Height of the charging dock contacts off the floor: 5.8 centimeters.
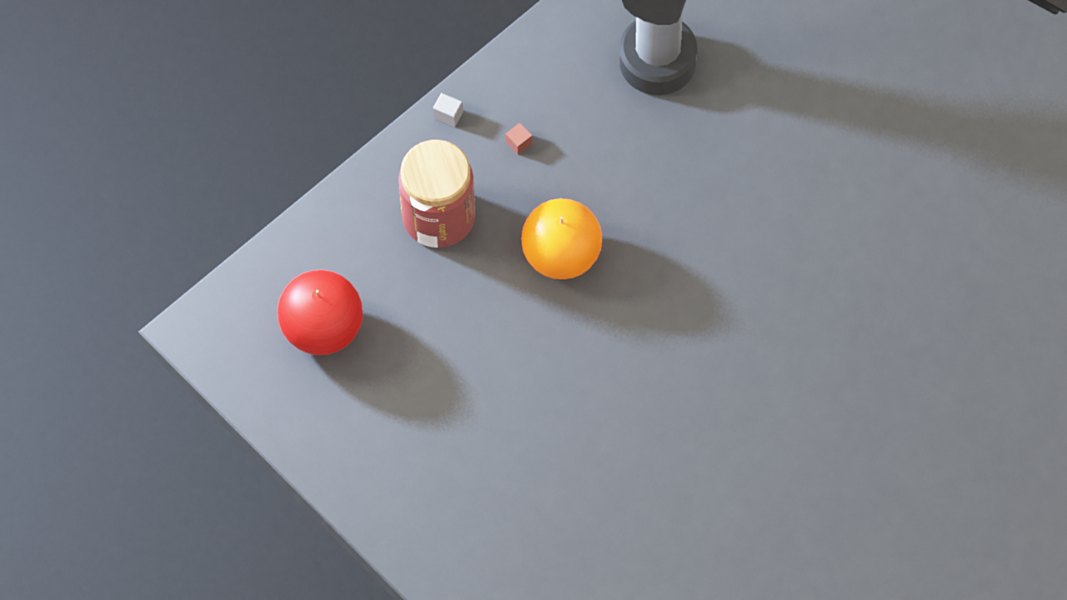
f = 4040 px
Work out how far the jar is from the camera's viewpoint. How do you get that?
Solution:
Actual size ~ 7.0 cm
Edges: (400, 196), (474, 191)
Size in pixels = sqrt((474 - 400)**2 + (196 - 191)**2) = 74 px
Depth = focal length * actual size / size in pixels = 4040 * 7.0 / 74 = 382.2 cm
